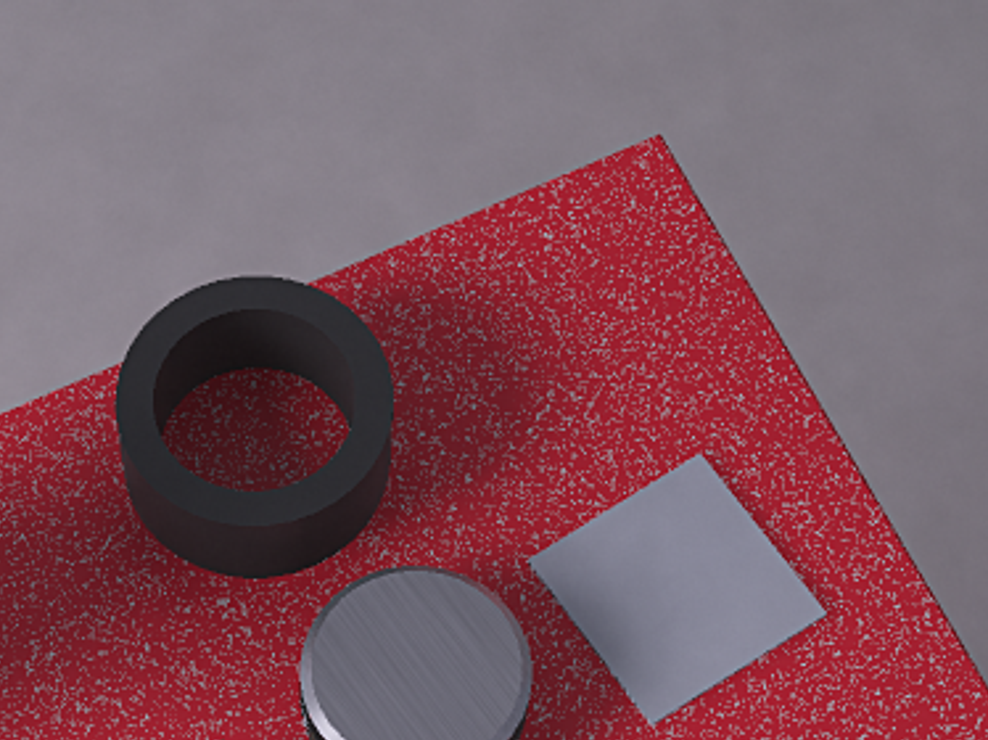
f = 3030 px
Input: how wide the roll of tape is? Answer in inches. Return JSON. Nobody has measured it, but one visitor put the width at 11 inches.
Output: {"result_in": 4}
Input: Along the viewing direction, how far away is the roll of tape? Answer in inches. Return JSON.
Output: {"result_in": 46}
